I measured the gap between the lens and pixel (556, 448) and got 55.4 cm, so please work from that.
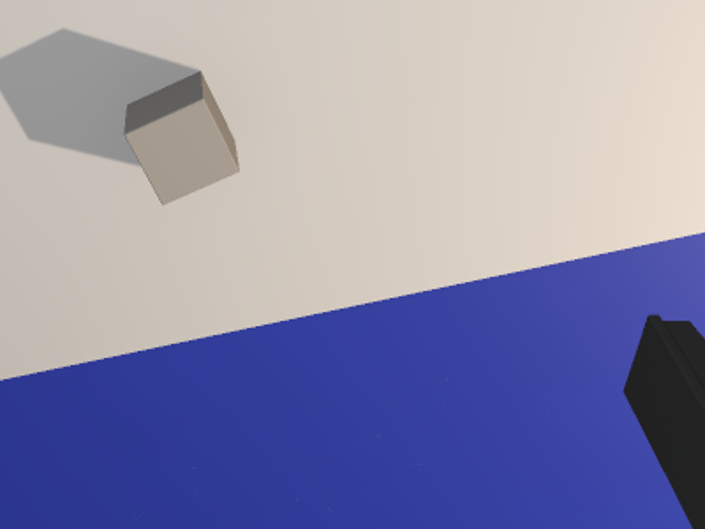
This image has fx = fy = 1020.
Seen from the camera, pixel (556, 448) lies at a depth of 55.4 cm.
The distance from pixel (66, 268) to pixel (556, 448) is 27.1 cm.
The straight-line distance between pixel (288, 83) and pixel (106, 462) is 22 cm.
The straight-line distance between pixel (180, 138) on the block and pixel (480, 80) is 13.3 cm.
